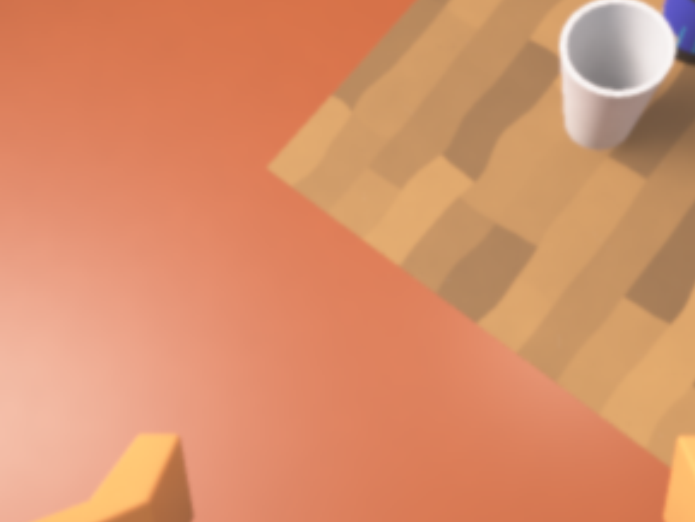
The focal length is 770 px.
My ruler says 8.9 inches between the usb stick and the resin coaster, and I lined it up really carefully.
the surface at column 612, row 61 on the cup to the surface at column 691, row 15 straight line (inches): 2.2
